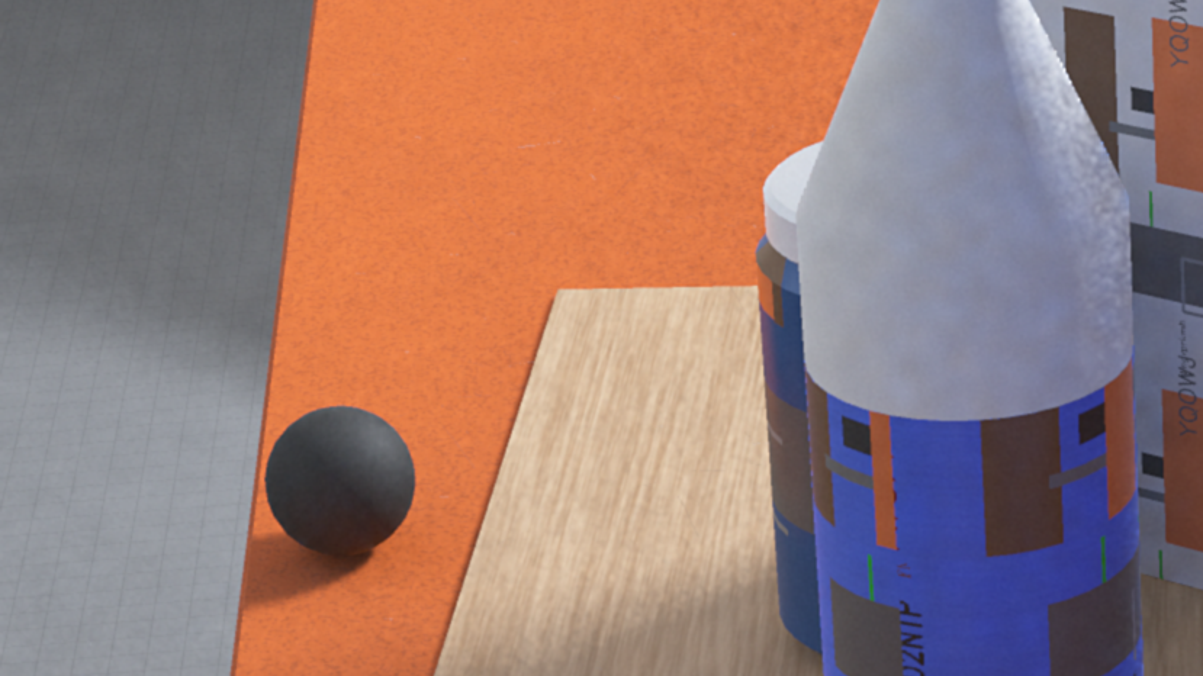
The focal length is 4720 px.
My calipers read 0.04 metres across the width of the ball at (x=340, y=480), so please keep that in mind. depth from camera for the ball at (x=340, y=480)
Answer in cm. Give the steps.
True size ~ 4.0 cm (from the question)
Edges: (264, 480), (415, 480)
Size in the image = 415 - 264 = 151 px
Distance = focal length * true size / size in the image = 4720 * 4.0 / 151 = 125.0 cm
